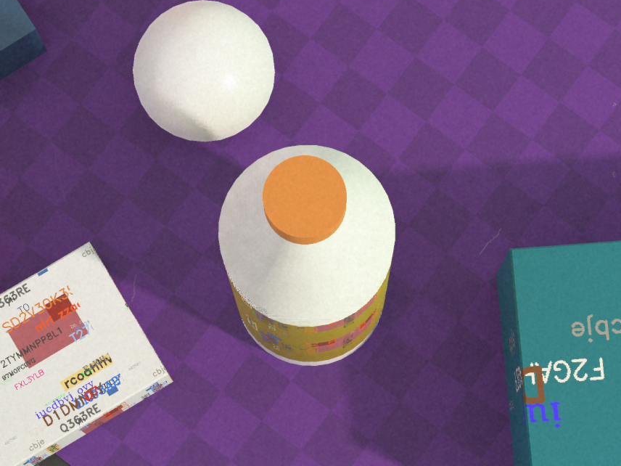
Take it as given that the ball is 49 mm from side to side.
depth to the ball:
663 mm
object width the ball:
49 mm
